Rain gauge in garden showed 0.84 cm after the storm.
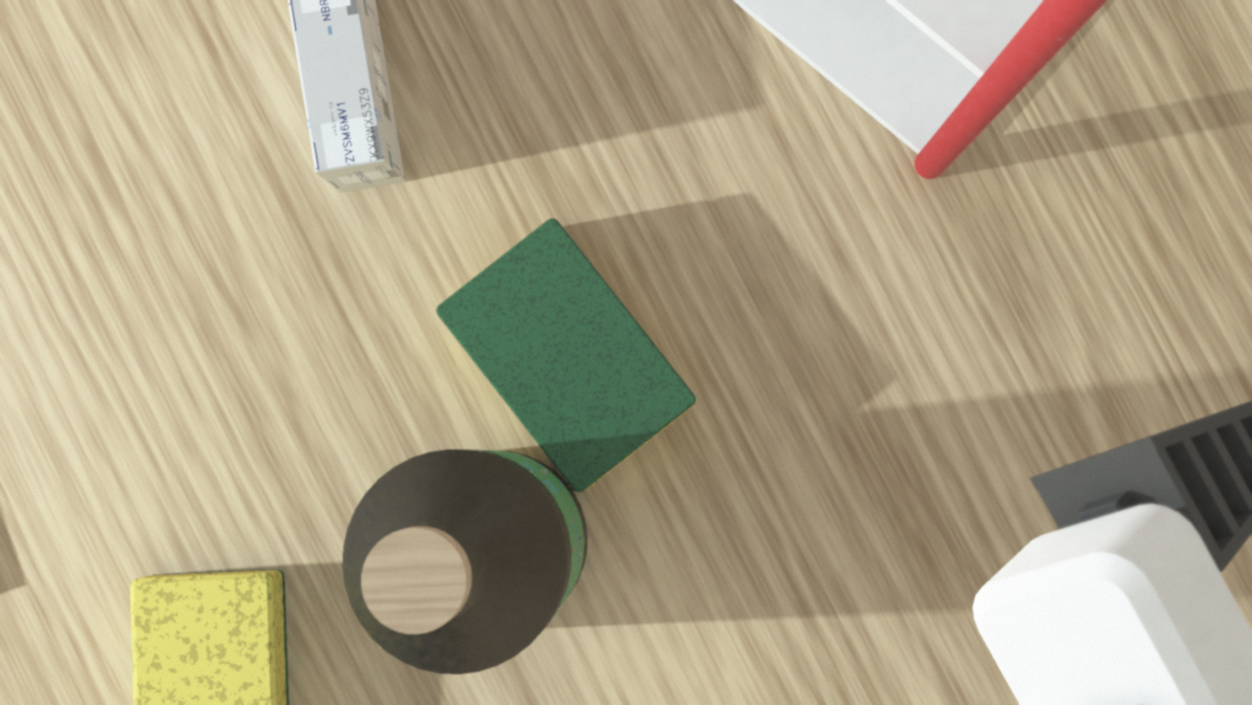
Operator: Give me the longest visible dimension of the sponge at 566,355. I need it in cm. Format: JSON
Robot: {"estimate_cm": 10}
